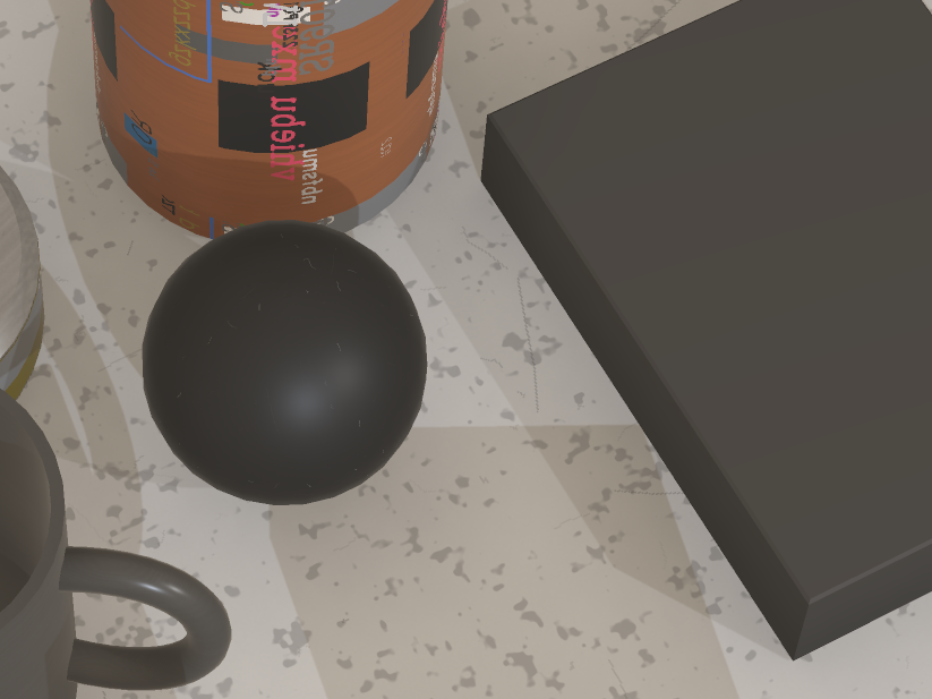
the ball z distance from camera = 922 mm
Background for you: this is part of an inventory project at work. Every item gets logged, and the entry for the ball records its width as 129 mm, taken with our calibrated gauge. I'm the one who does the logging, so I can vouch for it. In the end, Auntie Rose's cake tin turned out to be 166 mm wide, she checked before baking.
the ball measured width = 129 mm
